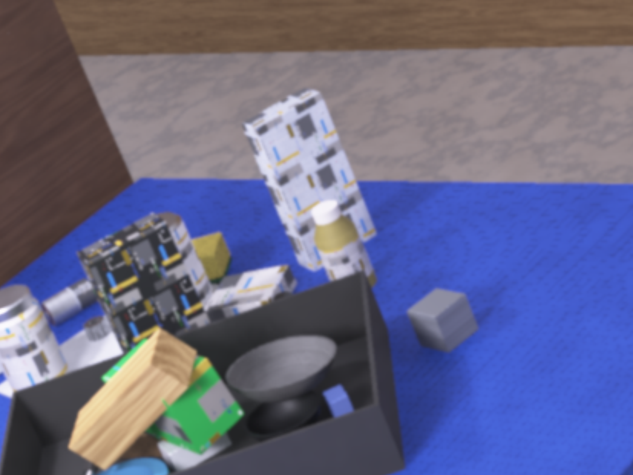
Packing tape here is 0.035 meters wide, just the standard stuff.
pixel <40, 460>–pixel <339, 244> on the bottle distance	0.4 meters.
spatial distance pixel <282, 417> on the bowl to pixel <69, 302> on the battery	0.5 meters.
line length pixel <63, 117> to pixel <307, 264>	0.5 meters.
